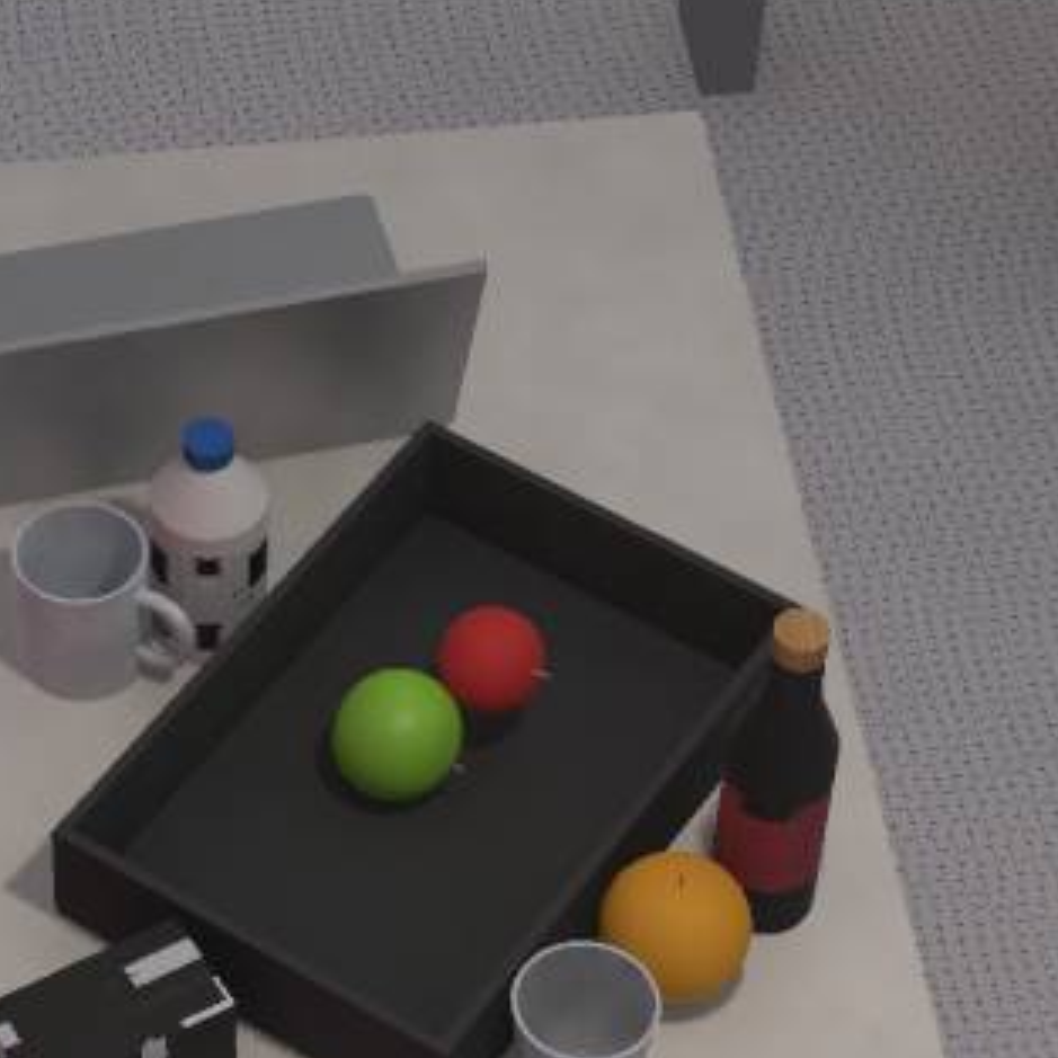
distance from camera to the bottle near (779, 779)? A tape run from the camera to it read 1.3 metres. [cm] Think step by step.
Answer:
Distance = 130.0 cm (as stated)
Answer: 130.0 cm
